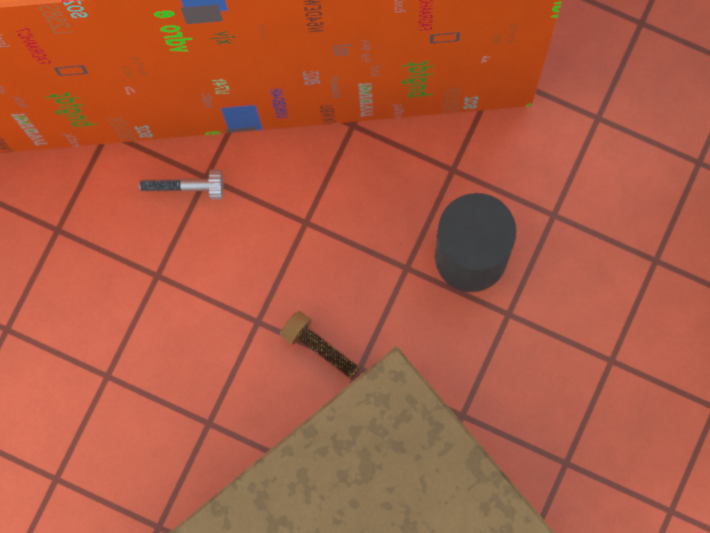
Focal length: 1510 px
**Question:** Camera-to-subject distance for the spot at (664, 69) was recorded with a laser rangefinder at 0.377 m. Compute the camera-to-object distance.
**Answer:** 0.377 m, as you mentioned.

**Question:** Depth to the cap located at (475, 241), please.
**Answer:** 0.341 m from the camera.

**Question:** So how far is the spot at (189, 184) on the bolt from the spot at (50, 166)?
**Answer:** Straight line: 0.036 m.

